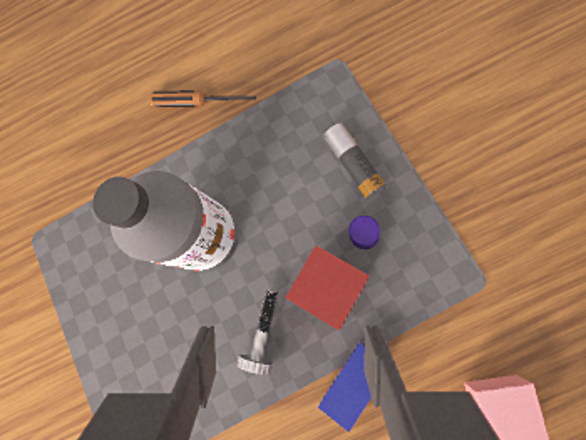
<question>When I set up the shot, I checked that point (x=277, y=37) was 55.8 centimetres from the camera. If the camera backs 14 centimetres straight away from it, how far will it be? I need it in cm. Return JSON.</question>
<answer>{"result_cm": 69.8}</answer>
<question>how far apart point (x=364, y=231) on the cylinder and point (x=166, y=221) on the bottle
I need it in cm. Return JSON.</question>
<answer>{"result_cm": 20.2}</answer>
